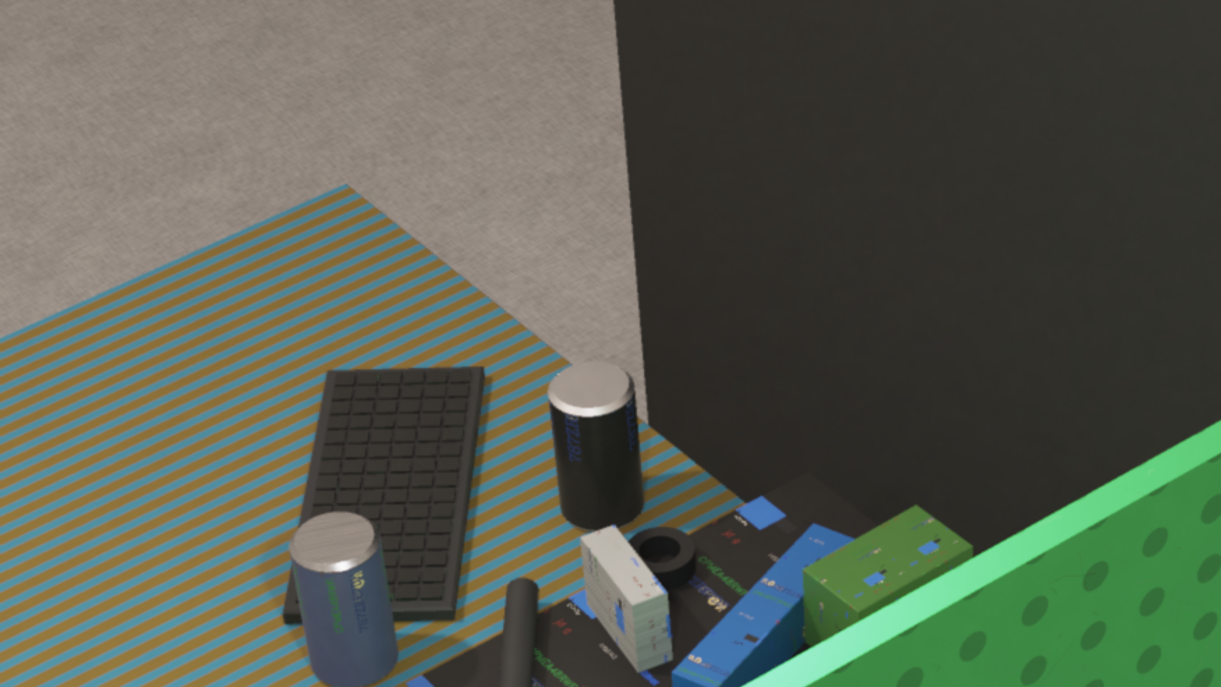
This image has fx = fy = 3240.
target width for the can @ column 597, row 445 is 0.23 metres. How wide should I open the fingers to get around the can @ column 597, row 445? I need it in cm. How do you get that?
Depth ≈ 246.6 cm
Edges: (555, 450), (638, 441)
Size in pixels = √((638 − 555)² + (450 − 441)²) = 83 px
Actual size = depth × size in pixels ÷ focal length = 246.6 × 83 ÷ 3240 = 6.3 cm
